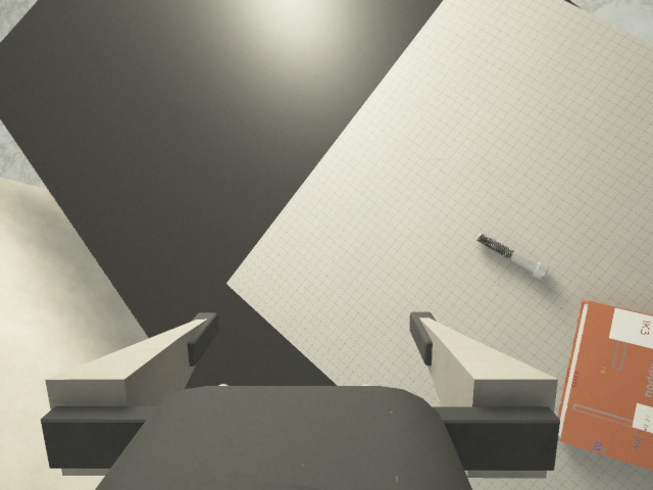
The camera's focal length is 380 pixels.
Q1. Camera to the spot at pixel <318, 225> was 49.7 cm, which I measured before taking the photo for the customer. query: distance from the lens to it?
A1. 49.7 cm.

